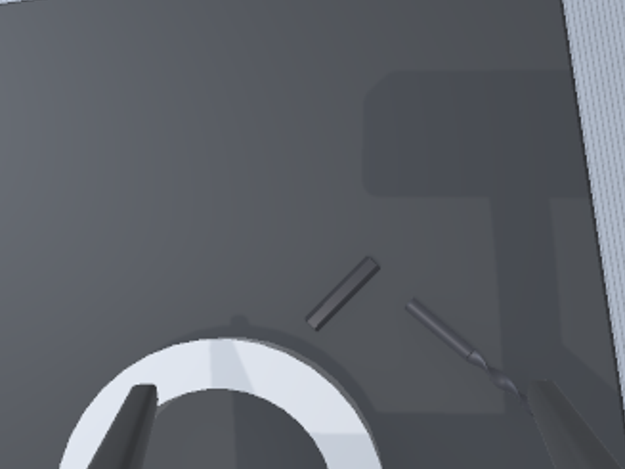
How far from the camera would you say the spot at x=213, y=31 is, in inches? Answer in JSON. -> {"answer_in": 10.1}
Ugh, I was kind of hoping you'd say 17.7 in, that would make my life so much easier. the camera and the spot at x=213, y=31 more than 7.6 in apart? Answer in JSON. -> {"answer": true}
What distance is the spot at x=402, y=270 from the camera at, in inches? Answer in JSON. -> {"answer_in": 9.4}
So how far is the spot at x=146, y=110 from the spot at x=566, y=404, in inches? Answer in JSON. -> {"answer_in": 7.2}
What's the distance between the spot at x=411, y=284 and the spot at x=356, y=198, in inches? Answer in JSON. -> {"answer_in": 1.5}
